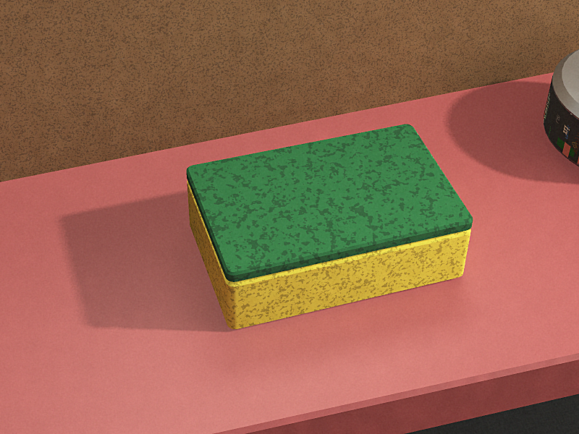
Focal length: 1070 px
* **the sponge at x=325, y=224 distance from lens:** 18.5 inches
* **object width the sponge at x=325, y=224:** 3.2 inches
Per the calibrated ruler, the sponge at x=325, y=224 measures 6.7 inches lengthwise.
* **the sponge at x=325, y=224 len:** 6.7 inches
